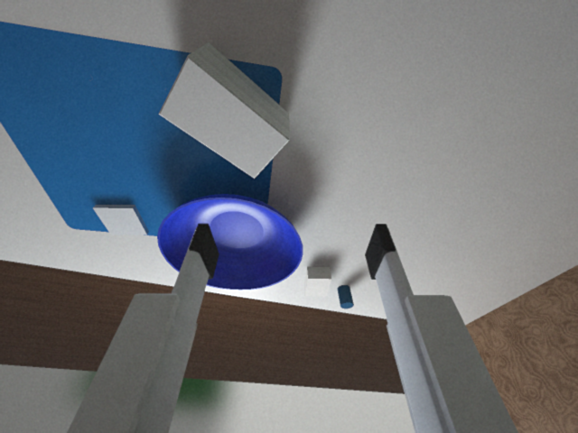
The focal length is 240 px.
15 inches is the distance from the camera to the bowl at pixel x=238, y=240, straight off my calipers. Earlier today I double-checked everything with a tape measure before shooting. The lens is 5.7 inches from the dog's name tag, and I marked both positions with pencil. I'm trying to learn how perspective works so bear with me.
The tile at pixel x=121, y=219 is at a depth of 13.5 inches.
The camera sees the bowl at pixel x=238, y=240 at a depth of 15 inches.
